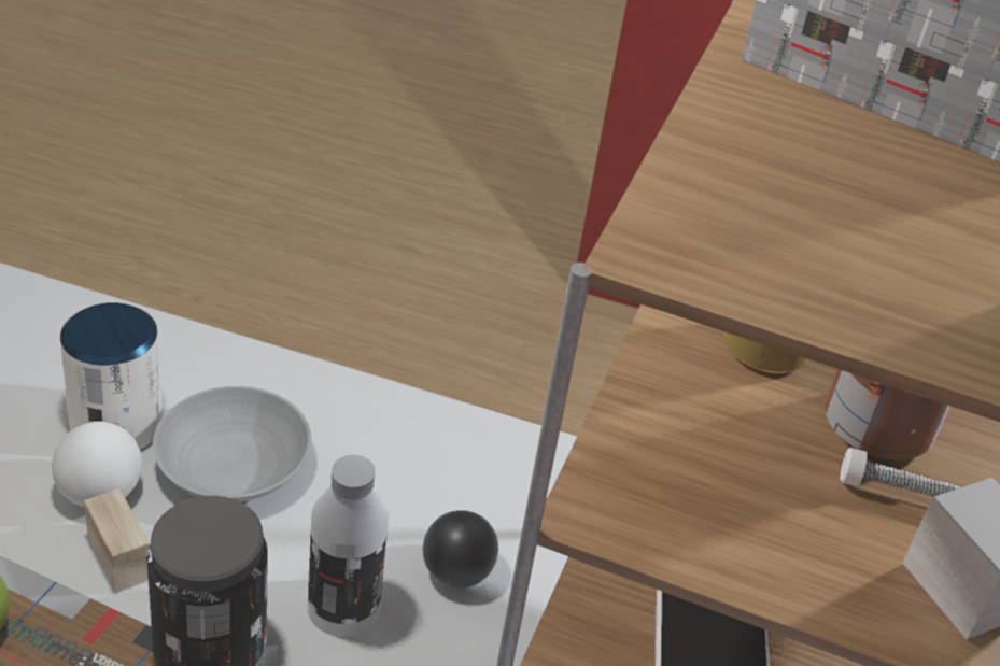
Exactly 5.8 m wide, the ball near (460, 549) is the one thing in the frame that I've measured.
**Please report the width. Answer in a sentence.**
That 5.8 m doesn't fit this picture. I'd estimate 5.8 centimeters.

